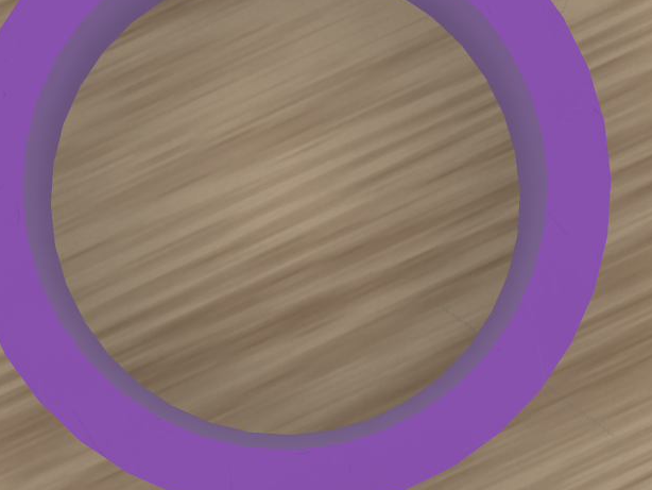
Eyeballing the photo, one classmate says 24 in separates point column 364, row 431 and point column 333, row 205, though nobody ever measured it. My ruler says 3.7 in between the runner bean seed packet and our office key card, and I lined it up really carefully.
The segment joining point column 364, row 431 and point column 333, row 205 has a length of 1.9 in.
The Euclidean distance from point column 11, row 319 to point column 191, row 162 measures 2.3 in.
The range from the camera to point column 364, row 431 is 16.3 in.
